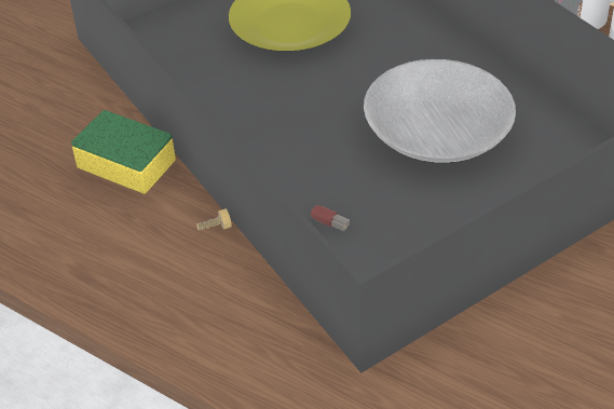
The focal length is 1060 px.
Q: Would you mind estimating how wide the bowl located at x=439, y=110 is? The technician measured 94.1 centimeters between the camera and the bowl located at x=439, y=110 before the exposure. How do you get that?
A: Distance from the camera = 94.1 cm (your figure)
Opposite edges: (364, 111), (515, 111)
Apparent size = 515 - 364 = 151 px
True size = distance from the camera · apparent size / focal length = 94.1 · 151 / 1060 = 13.4 cm
